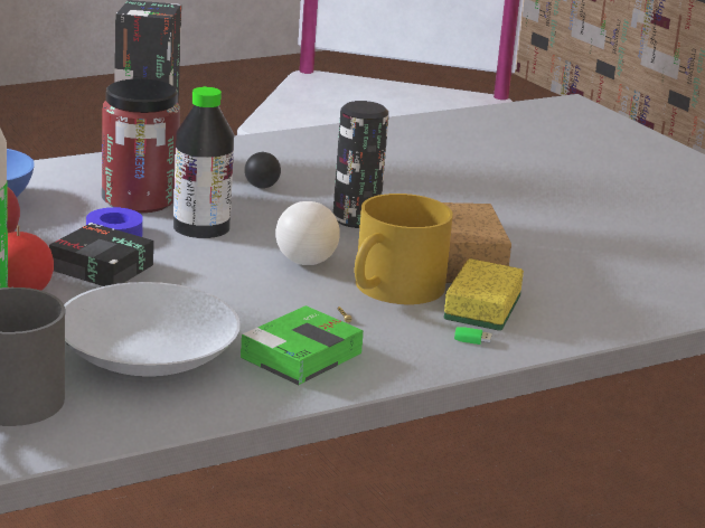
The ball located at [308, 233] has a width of 0.07 m.
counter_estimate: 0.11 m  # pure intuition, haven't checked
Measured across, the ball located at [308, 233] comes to 0.07 m.
